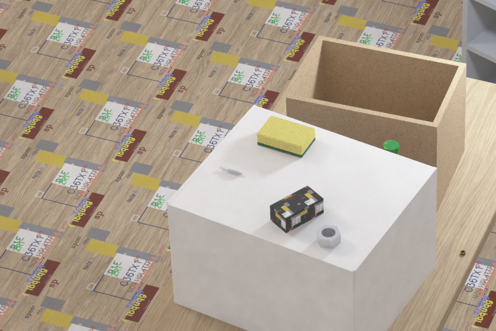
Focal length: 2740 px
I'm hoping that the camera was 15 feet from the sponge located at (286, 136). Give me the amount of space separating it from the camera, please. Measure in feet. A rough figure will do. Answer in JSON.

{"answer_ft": 17}

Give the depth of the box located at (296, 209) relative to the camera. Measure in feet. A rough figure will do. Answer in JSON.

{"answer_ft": 16}

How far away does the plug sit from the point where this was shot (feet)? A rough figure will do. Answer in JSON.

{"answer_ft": 16}

